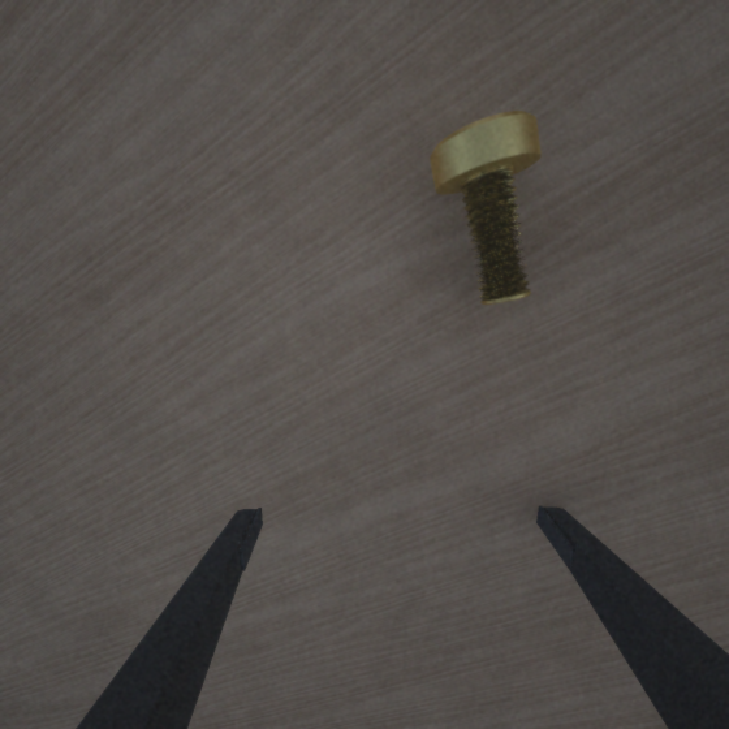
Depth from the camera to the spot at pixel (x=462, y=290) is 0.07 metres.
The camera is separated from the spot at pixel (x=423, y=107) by 0.06 metres.
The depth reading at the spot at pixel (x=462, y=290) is 0.07 metres.
